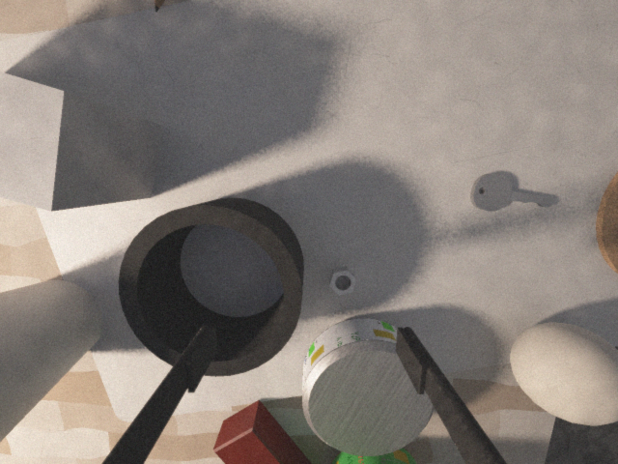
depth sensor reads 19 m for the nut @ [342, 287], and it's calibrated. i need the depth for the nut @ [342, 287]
Roughly 18.6 centimetres. The 19 m figure must have the wrong number or unit.

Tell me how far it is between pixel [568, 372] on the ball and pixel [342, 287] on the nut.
13.2 centimetres

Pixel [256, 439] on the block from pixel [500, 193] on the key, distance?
22.9 centimetres

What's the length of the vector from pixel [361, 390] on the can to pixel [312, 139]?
15.8 centimetres

